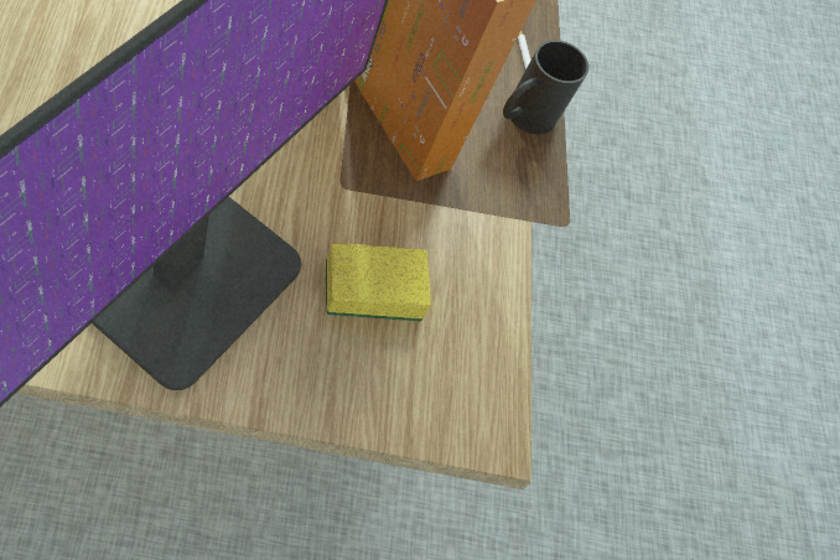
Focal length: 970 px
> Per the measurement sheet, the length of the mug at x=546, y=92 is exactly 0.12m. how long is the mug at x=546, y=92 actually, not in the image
0.12m
